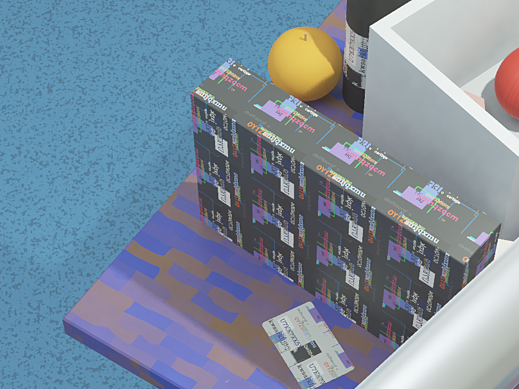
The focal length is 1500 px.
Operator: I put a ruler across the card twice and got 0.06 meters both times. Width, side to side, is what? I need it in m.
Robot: 0.06 meters
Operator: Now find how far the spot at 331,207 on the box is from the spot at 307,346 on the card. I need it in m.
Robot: 0.19 meters
